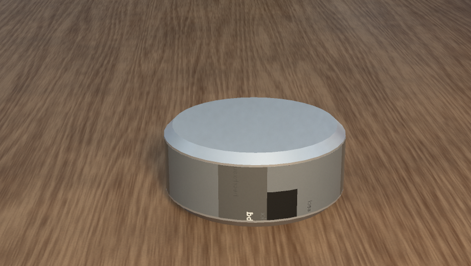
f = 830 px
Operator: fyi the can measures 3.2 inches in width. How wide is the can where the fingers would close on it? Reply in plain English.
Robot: The stated value is 3.2 inches.
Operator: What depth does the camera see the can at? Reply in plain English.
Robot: It's 13.8 inches away.
